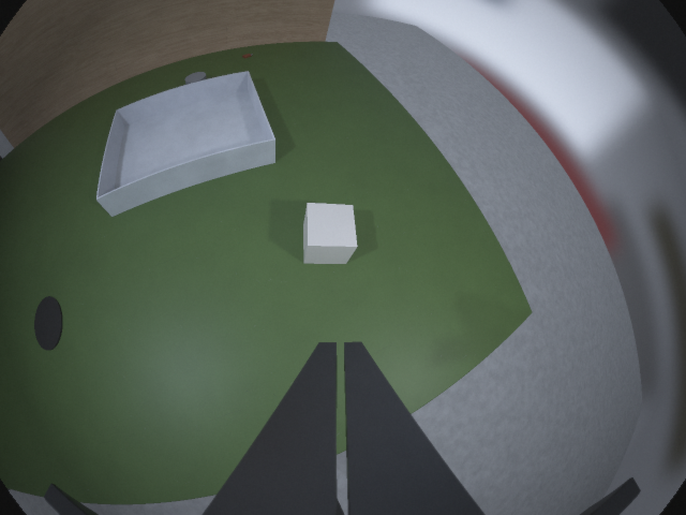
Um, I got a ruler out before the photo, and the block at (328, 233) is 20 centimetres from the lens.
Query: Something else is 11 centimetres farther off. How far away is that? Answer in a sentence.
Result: Going by the figure you gave, it's 31 centimetres.
